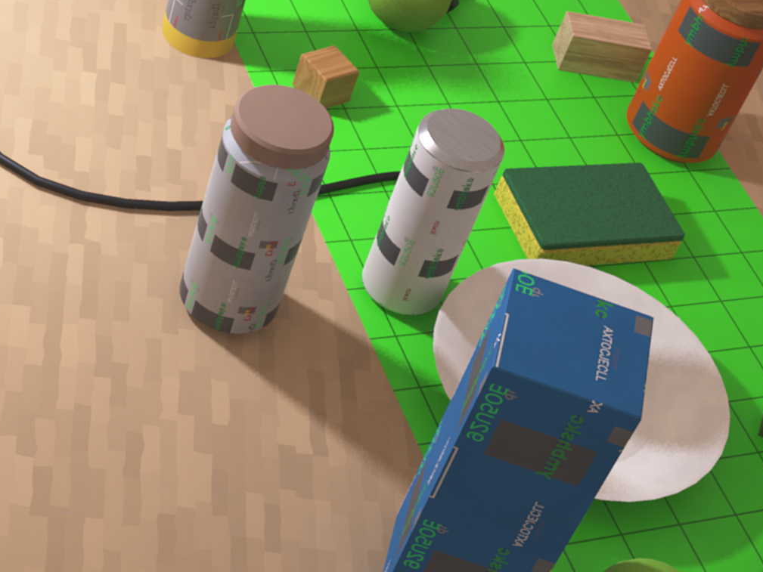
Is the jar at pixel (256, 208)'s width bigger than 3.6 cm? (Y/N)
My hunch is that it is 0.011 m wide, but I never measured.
Y
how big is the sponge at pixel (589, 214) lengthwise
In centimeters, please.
11.7 cm
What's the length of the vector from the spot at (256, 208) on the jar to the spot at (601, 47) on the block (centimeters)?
43.4 cm
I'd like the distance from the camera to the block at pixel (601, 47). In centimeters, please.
131.9 cm
